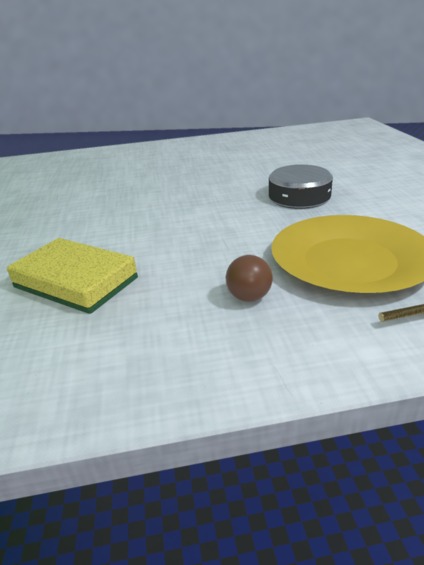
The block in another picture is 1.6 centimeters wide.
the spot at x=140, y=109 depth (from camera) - 358.1 centimeters
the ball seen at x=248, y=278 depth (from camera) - 36.8 centimeters
